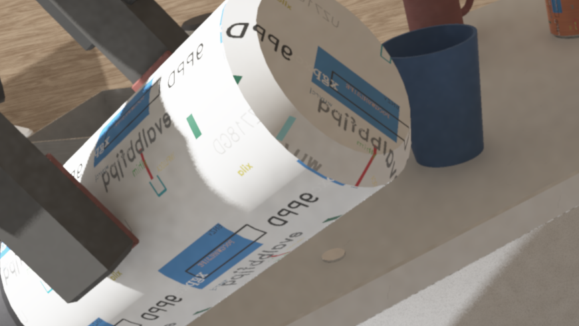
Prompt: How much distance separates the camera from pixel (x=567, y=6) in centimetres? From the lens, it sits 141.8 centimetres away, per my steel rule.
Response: 141.8 centimetres

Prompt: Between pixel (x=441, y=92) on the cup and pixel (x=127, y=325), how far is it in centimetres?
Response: 73.3 centimetres

